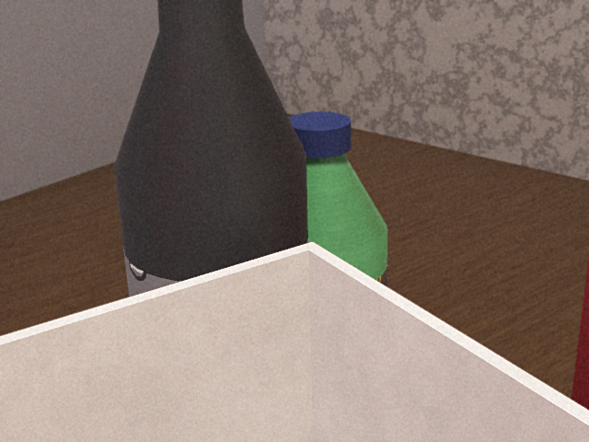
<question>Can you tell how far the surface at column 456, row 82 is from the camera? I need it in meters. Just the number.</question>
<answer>3.425</answer>
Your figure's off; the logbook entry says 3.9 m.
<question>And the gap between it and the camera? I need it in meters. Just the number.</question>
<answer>3.9</answer>
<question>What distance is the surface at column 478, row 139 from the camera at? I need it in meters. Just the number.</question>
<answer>3.924</answer>
